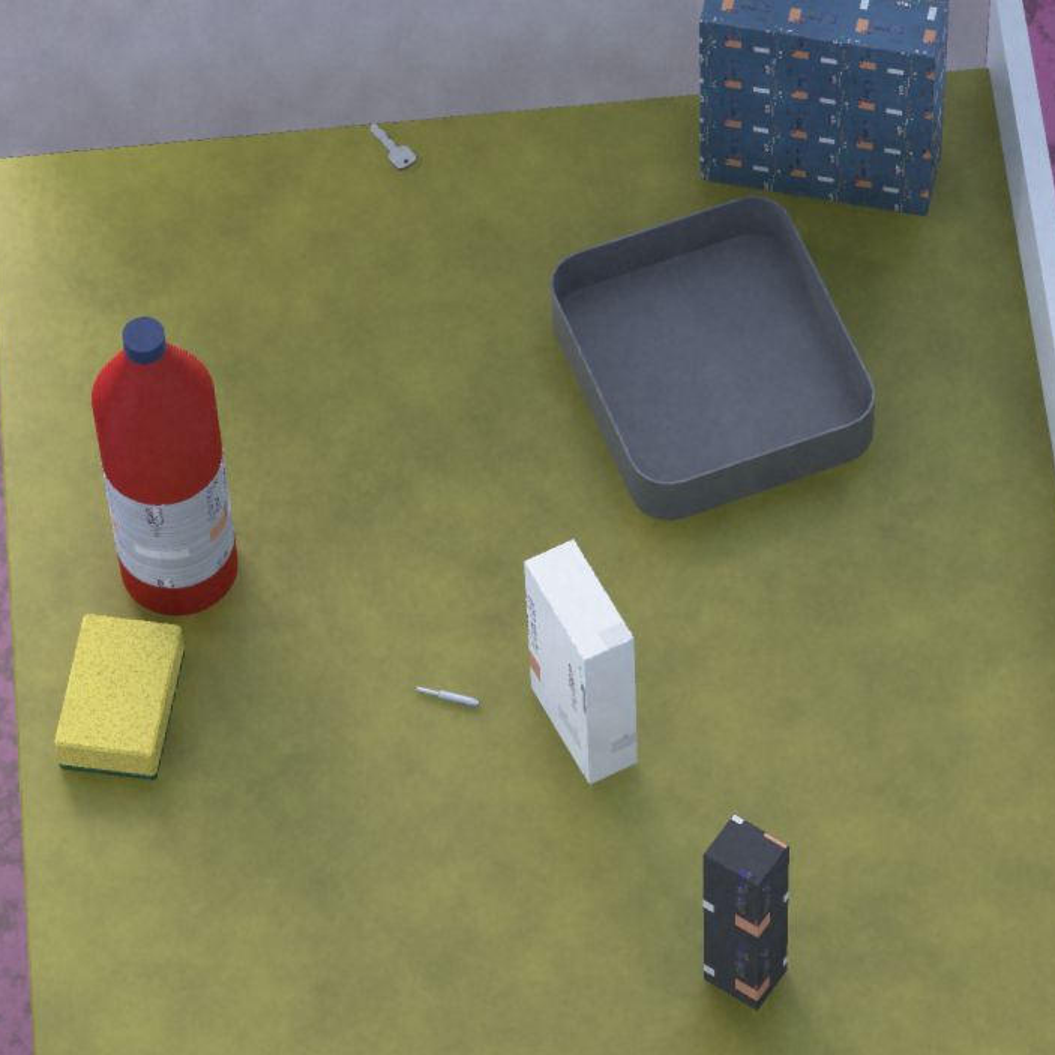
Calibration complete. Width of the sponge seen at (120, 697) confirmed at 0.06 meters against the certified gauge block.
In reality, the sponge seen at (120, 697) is 0.06 meters wide.
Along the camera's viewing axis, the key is 3.46 meters out.
